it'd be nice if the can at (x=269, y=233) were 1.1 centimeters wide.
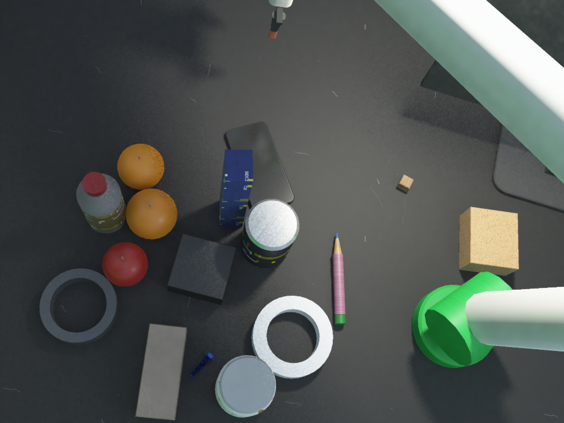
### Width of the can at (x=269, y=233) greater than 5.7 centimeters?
yes

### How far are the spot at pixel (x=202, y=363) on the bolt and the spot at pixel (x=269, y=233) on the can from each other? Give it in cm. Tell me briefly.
I'd say 20.8 centimeters.

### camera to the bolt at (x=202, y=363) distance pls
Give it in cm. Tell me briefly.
91.2 centimeters from the camera.

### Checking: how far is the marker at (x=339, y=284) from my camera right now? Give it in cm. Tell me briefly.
Around 96.6 centimeters.

